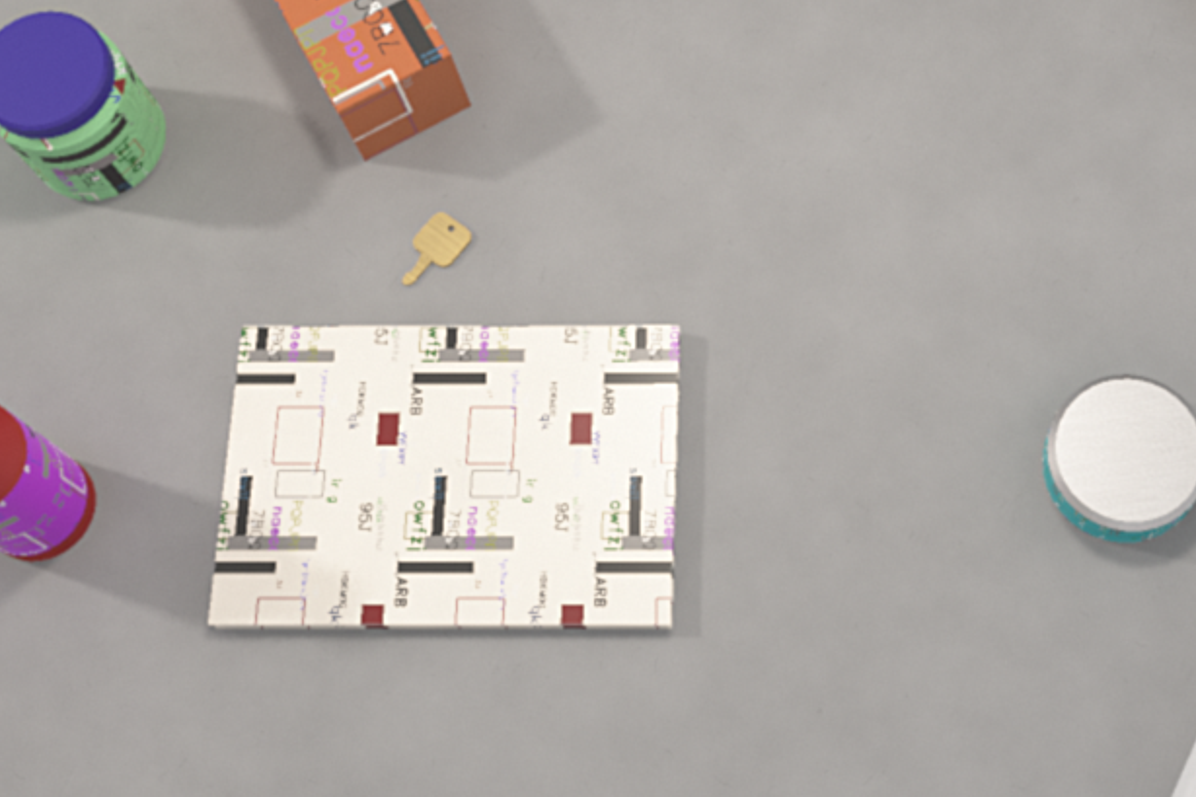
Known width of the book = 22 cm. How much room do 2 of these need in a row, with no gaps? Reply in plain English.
Going by the figure you gave, it's 44 cm.
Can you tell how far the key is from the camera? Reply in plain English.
Along the camera's viewing axis, the key is 146.8 cm out.
